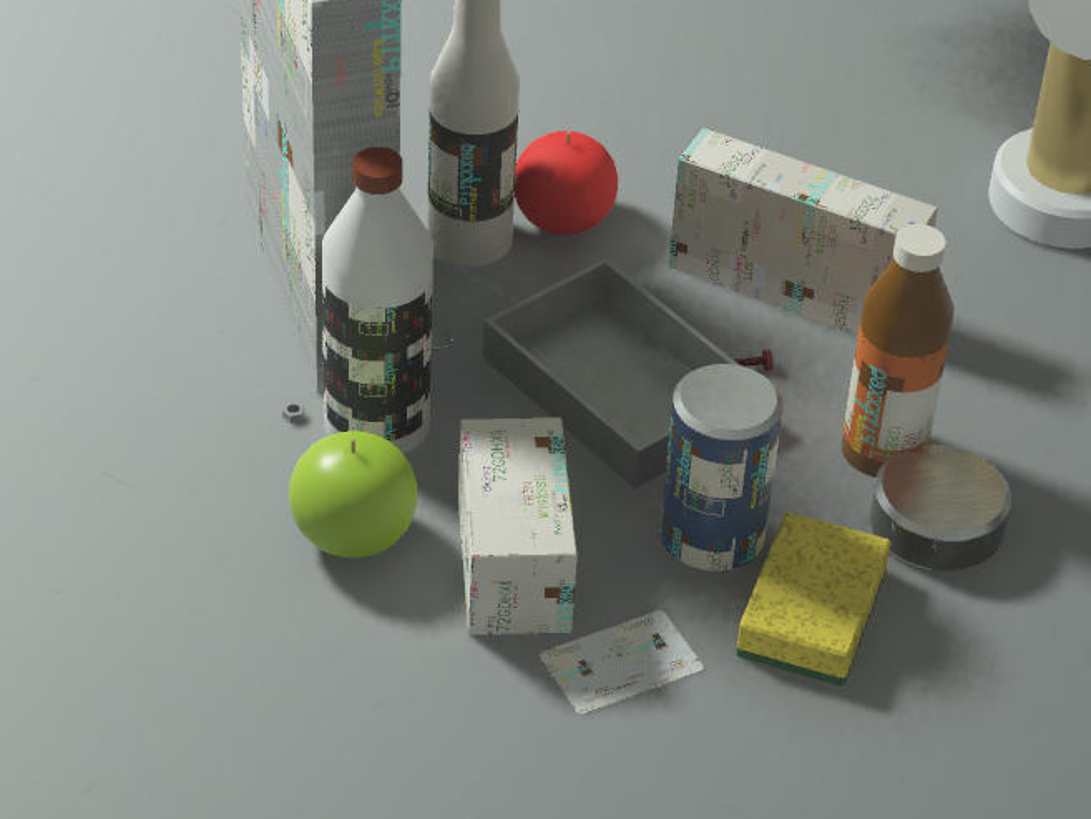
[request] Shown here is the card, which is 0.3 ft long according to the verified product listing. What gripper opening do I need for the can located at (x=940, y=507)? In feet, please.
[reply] 0.3 ft
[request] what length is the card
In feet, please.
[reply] 0.3 ft
